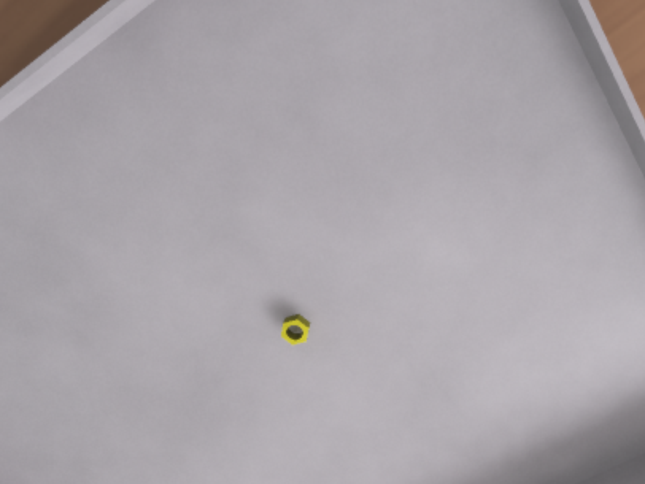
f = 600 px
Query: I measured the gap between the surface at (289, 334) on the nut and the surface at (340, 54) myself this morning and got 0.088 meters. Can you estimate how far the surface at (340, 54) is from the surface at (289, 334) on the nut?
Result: 0.088 meters.
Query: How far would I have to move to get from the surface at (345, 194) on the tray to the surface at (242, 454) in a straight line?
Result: 0.106 meters.
